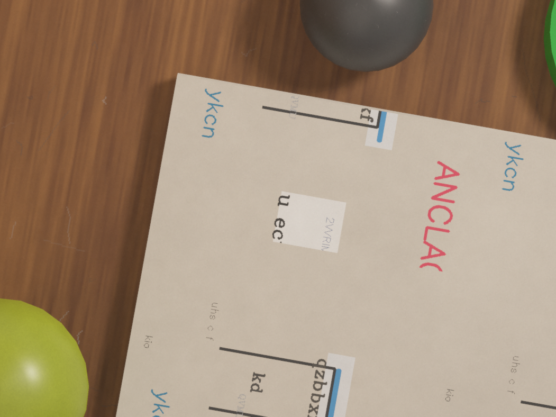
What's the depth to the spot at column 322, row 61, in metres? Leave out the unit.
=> 1.04
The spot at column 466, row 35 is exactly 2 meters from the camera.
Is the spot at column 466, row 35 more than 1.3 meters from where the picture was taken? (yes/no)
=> yes
